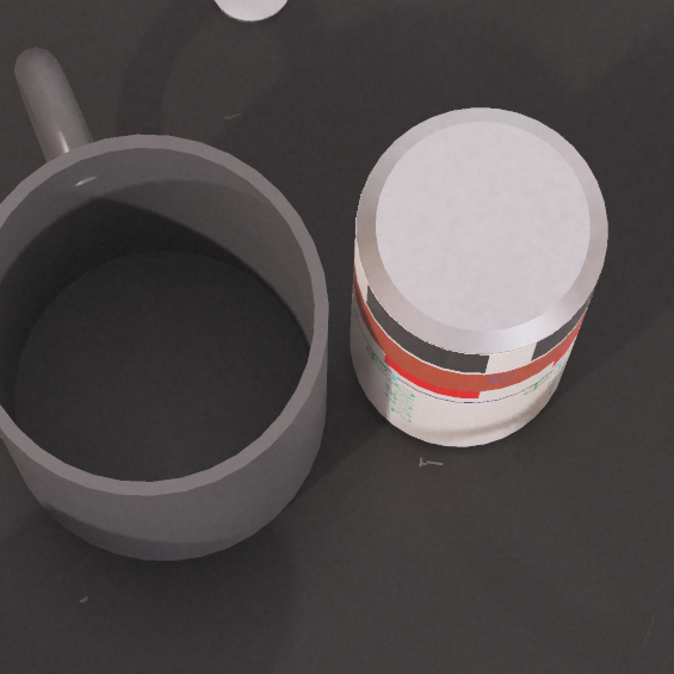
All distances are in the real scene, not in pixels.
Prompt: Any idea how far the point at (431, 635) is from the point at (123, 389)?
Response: 9.6 cm.

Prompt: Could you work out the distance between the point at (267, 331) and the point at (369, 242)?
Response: 13 cm.

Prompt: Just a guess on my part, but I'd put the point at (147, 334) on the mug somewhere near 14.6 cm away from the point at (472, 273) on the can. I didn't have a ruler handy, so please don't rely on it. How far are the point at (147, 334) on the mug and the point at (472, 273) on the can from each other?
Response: 15 cm.

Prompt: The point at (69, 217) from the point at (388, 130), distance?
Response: 10.6 cm.

